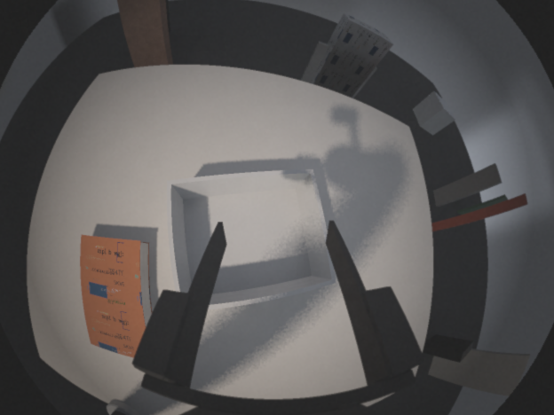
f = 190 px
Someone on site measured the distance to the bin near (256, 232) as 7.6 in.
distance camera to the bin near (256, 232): 7.6 in
